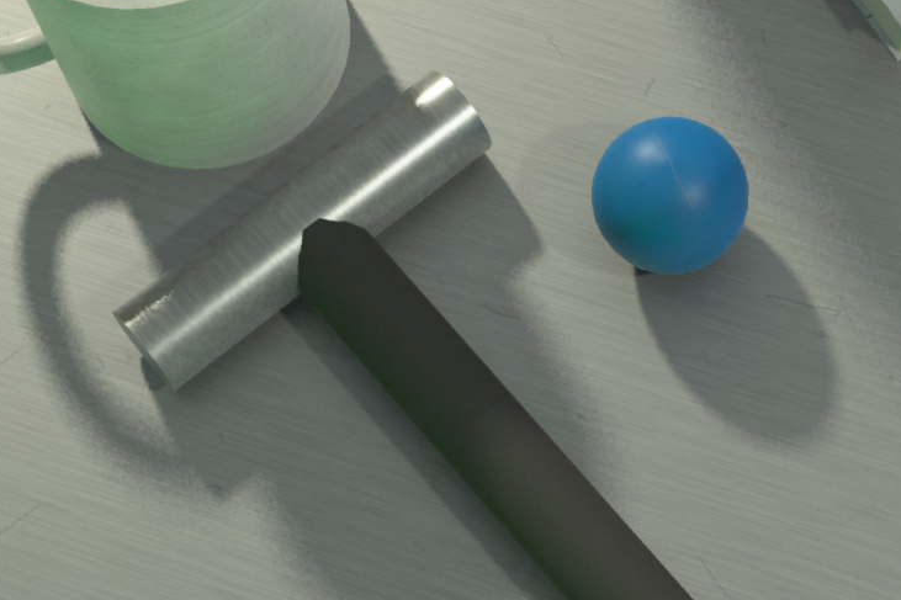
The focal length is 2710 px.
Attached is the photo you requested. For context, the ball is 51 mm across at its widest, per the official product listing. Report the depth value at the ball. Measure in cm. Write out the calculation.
Physical span: about 5.1 cm, as given
Opposite edges: (592, 195), (747, 195)
Span in pixels = 747 - 592 = 155 px
Distance from the camera = focal length * physical span / span in pixels = 2710 * 5.1 / 155 = 89.2 cm
